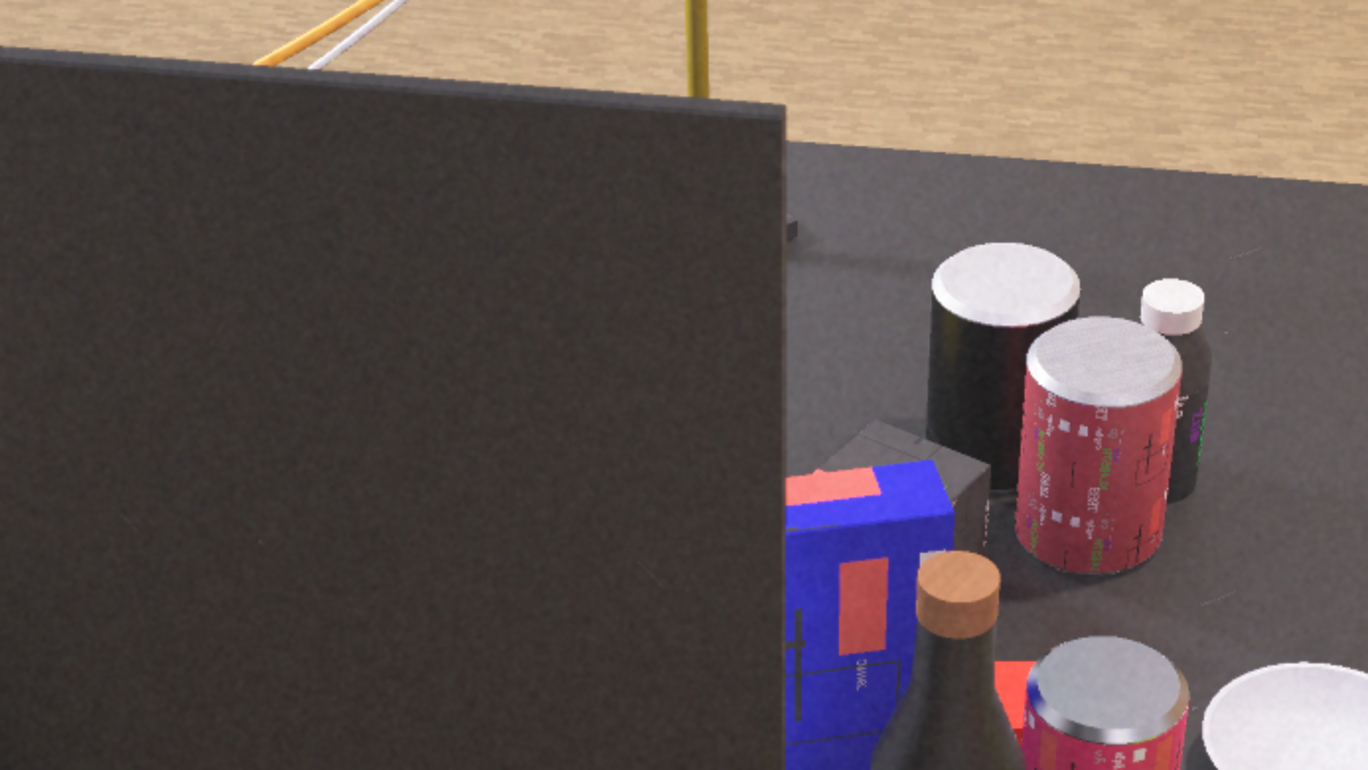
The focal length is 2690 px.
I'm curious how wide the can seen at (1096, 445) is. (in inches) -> approx. 2.8in
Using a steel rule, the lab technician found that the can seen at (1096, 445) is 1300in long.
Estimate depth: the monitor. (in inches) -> approx. 34.2in
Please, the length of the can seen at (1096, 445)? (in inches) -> It looks closer to 4.9in, so I'd double-check that 1300in.
